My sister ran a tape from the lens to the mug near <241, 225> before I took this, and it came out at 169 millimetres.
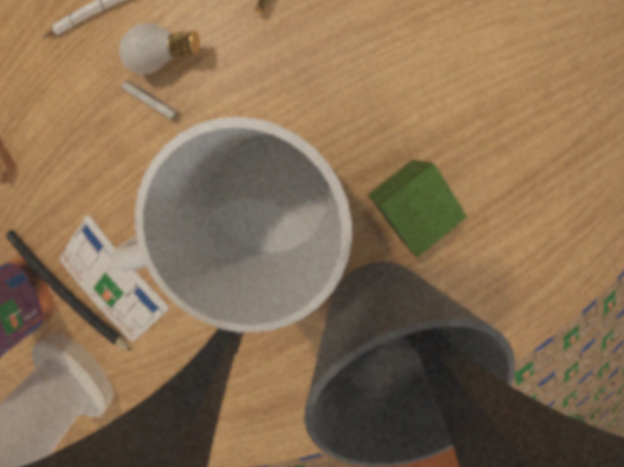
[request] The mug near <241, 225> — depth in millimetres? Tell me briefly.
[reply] It's 169 mm.
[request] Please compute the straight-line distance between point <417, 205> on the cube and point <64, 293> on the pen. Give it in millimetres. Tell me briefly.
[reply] 248 mm
